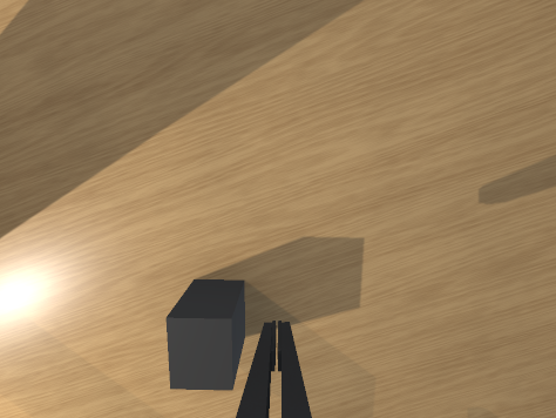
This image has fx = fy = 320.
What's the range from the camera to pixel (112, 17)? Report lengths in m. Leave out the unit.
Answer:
0.194
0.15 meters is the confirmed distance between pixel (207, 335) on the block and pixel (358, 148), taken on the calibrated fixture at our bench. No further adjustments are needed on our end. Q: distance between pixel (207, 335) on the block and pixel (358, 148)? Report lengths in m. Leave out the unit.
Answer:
0.15
